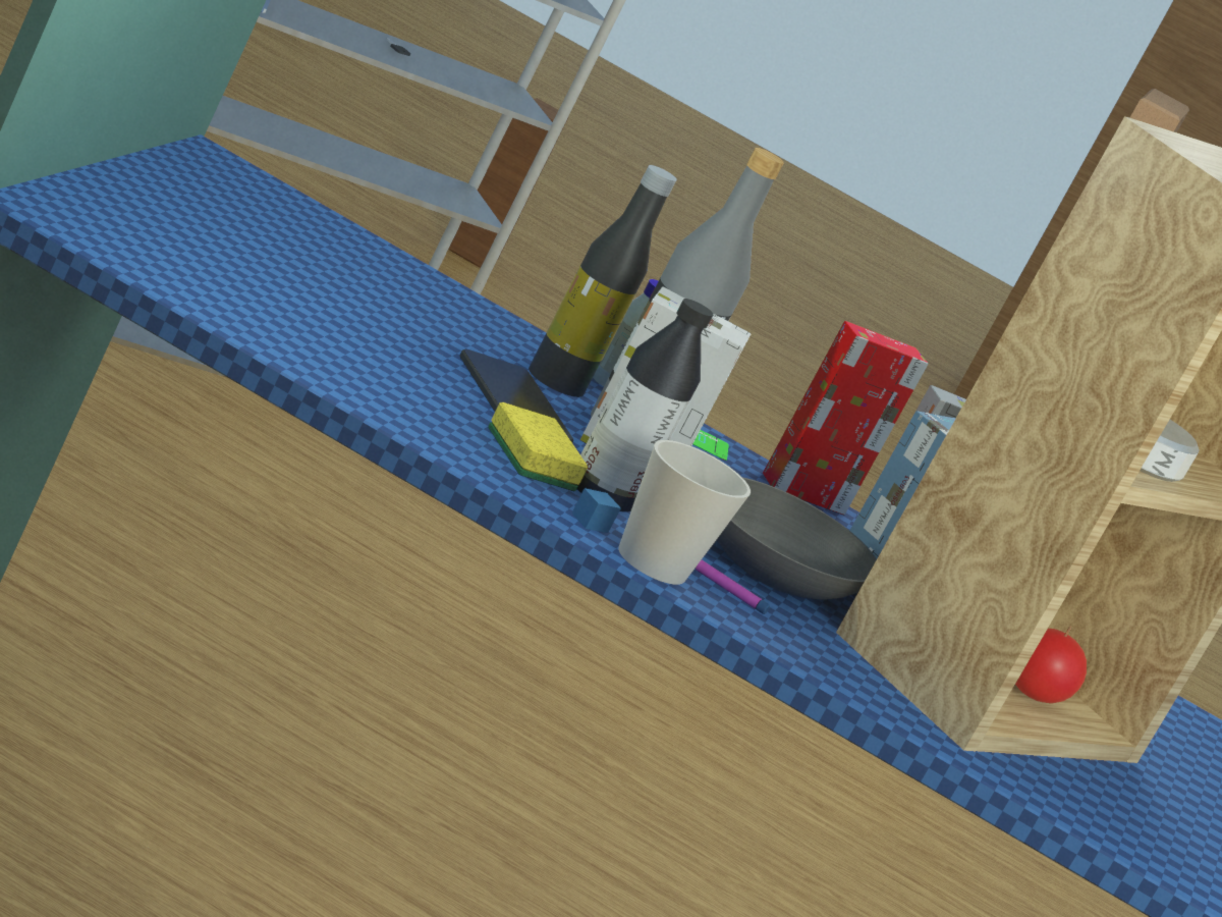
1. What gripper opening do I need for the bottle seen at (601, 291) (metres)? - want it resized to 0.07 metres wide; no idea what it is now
0.06
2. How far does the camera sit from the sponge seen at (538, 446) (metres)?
2.71
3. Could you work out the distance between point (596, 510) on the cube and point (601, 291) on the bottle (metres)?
0.34
